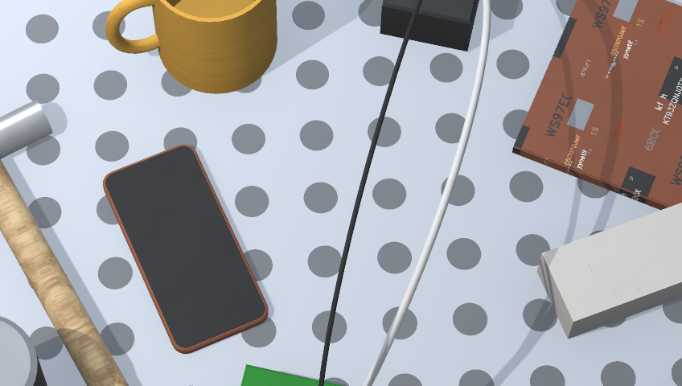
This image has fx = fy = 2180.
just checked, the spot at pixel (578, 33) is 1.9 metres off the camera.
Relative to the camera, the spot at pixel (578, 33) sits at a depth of 1.9 metres.
